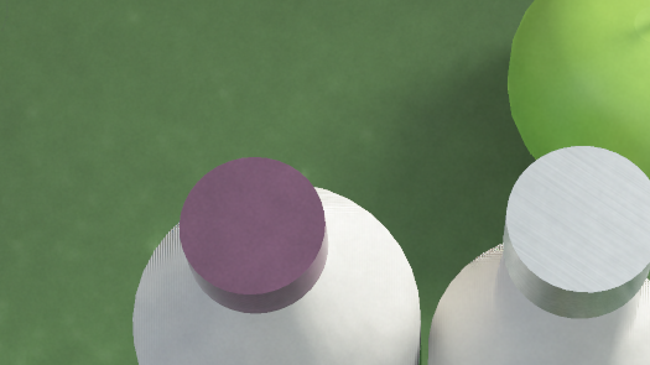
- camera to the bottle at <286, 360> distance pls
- approximately 0.396 m
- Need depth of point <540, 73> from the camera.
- approximately 0.542 m
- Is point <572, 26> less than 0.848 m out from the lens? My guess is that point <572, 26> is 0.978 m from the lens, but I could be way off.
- yes
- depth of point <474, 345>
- approximately 0.406 m
